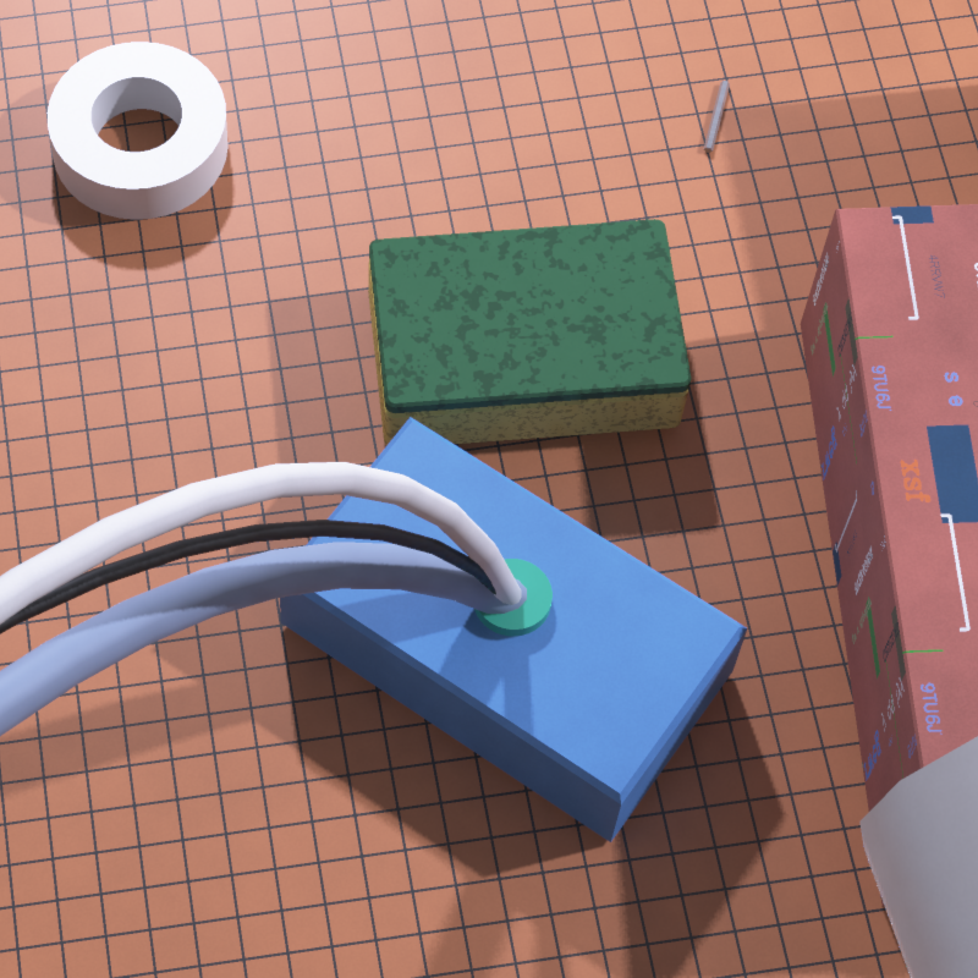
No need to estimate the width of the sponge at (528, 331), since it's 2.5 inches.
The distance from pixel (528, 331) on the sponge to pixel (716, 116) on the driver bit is 4.6 inches.
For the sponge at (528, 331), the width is 2.5 inches.
